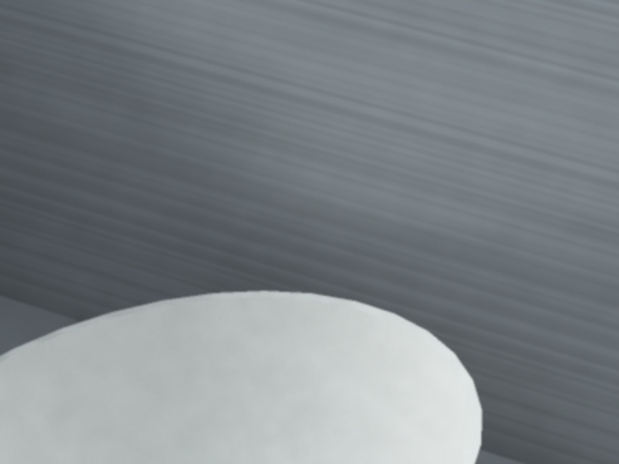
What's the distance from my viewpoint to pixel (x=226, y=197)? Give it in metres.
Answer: Approximately 0.784 m.
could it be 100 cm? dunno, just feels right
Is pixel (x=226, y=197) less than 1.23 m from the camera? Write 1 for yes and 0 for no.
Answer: 1
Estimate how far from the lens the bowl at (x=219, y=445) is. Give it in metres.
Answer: About 0.751 m from the camera.
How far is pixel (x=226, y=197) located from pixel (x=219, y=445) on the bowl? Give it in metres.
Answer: Roughly 0.076 m in a straight line.
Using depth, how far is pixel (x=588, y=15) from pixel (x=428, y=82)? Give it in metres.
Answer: They're about 0.054 m apart.
